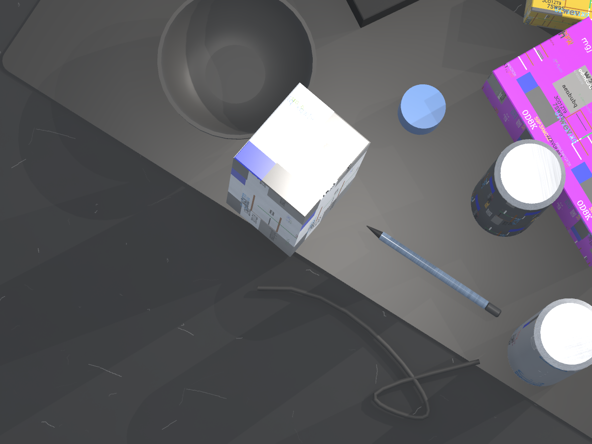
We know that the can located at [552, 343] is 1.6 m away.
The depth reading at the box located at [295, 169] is 1.56 m.
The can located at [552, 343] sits 1.6 m from the camera.
